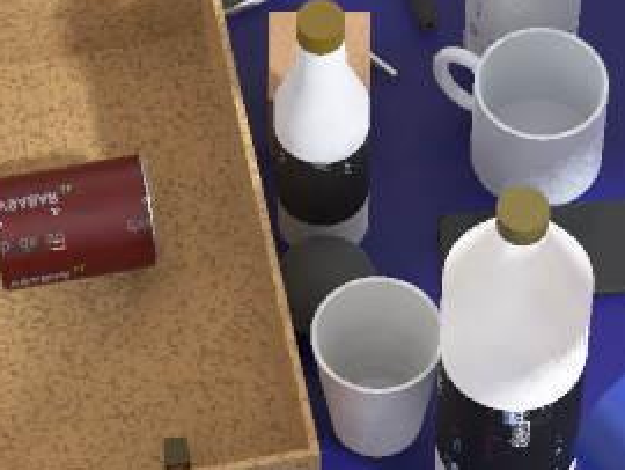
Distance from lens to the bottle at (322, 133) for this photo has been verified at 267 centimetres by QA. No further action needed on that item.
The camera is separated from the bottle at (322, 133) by 267 centimetres.
